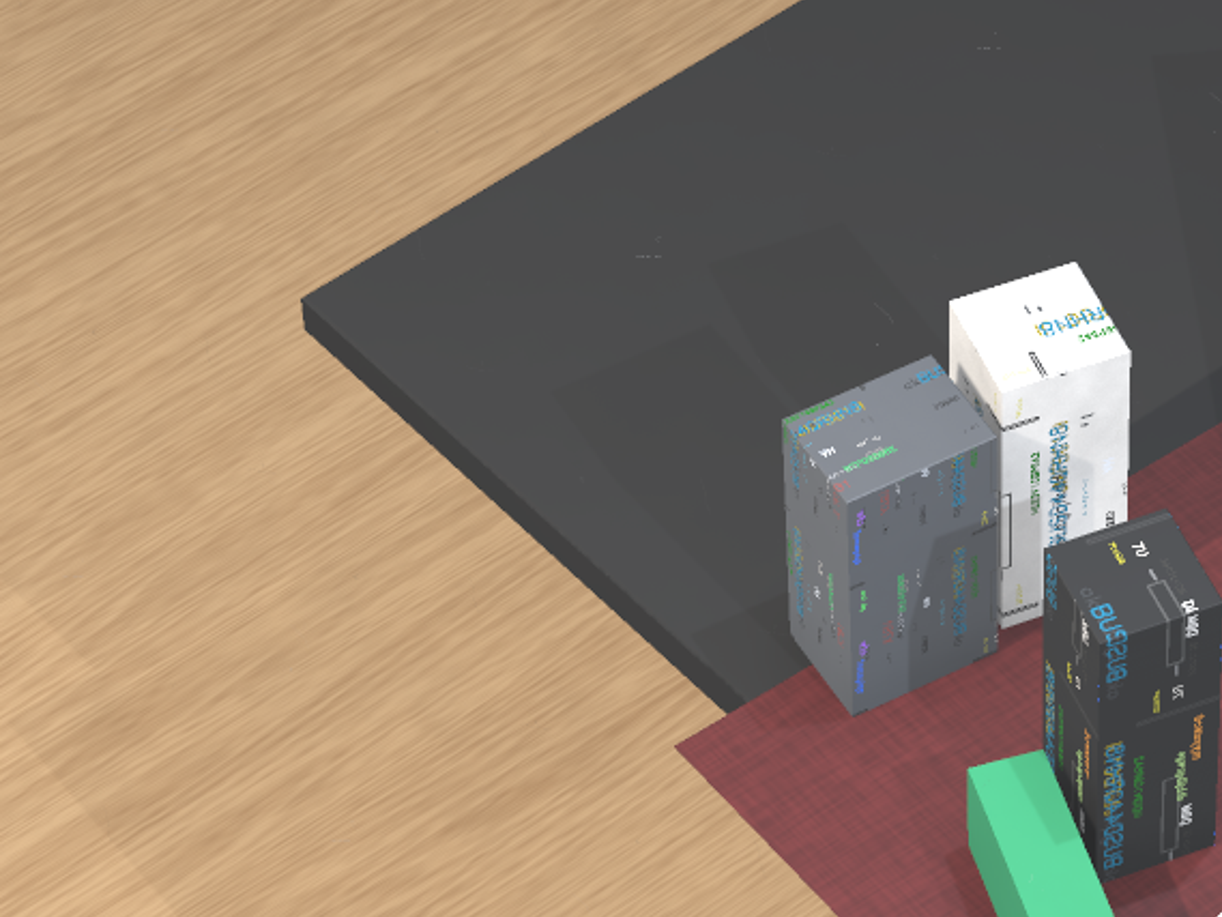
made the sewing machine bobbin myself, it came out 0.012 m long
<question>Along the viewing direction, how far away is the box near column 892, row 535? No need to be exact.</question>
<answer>~3.3 m</answer>
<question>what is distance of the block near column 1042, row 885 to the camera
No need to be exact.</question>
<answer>~3.2 m</answer>
